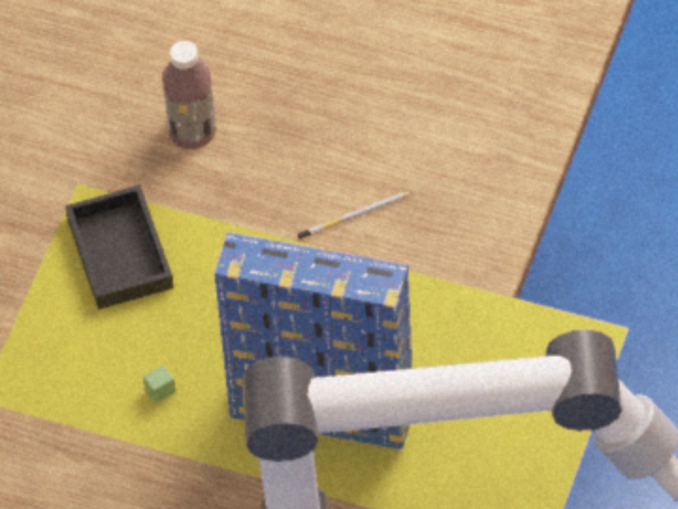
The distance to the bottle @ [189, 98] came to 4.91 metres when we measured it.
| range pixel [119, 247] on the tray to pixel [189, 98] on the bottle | 0.19 metres |
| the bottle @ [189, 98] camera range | 4.91 metres |
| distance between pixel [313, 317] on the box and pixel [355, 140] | 0.47 metres |
